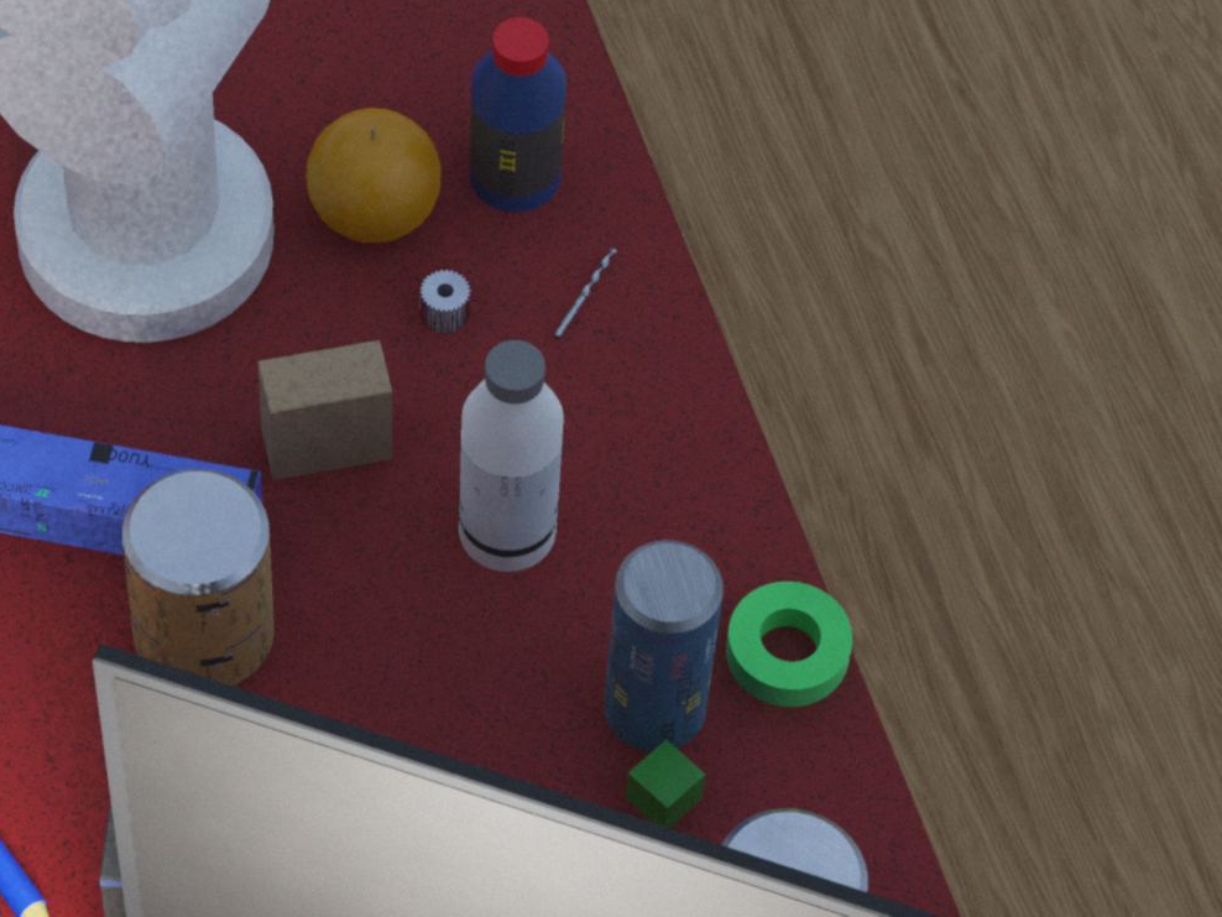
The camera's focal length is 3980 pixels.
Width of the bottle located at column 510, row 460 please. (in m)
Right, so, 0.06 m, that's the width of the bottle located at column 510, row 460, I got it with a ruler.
0.06 m
